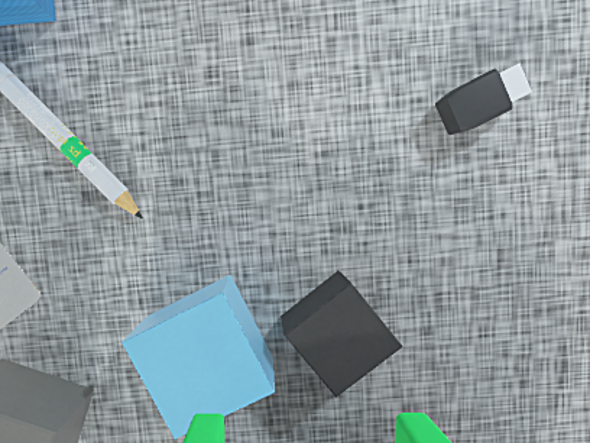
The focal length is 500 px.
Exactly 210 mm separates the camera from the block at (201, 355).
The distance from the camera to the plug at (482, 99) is 244 mm.
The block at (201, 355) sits 210 mm from the camera.
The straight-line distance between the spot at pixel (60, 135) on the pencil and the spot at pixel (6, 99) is 38 mm.
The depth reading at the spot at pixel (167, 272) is 257 mm.
